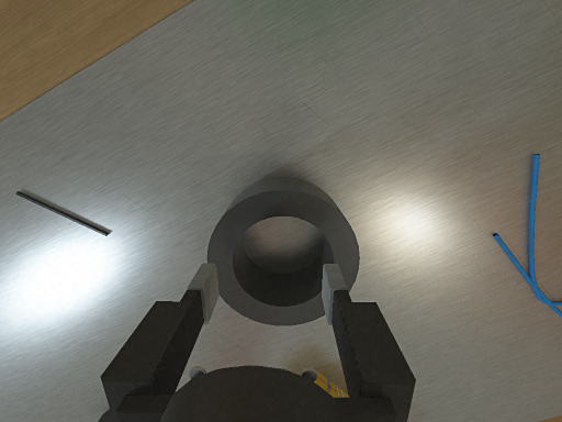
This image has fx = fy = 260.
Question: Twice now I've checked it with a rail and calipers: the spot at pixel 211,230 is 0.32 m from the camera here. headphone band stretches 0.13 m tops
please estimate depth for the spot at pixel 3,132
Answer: 0.29 m

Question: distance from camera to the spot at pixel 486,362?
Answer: 0.38 m

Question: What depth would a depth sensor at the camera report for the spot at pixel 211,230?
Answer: 0.32 m

